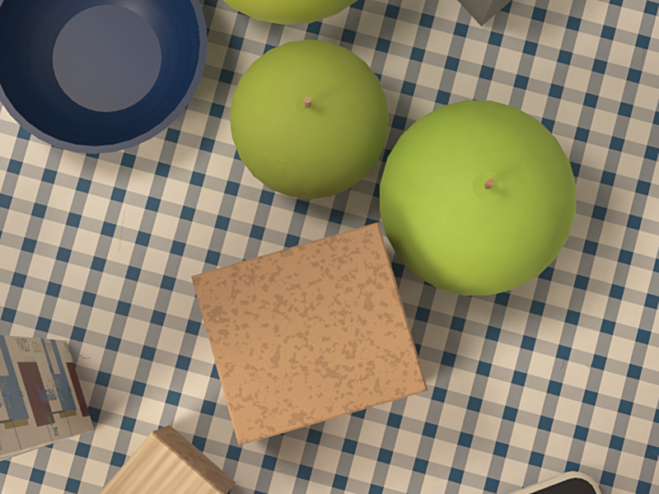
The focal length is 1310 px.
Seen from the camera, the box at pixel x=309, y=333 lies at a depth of 18.8 inches.
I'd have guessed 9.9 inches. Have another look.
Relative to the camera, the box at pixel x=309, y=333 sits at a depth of 18.8 inches.
